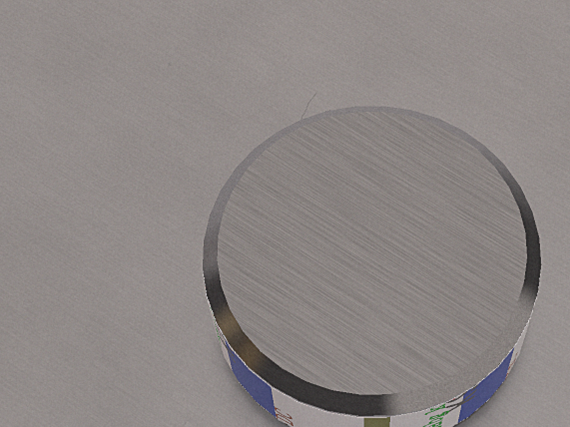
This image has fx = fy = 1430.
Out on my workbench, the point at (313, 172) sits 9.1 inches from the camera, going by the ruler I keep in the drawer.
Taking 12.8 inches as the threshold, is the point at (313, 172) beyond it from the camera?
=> No
